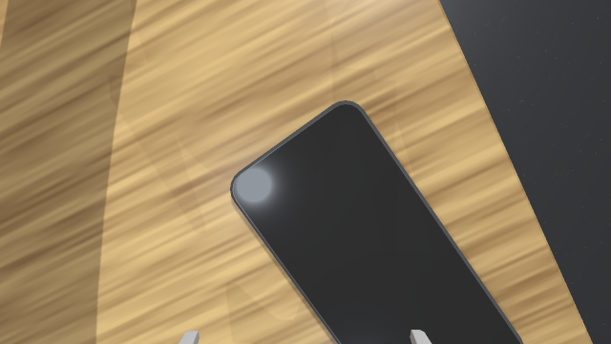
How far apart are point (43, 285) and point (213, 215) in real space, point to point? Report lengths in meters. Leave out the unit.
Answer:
0.099
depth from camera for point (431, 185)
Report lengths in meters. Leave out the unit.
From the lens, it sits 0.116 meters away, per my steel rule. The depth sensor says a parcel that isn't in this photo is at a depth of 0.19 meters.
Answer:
0.116
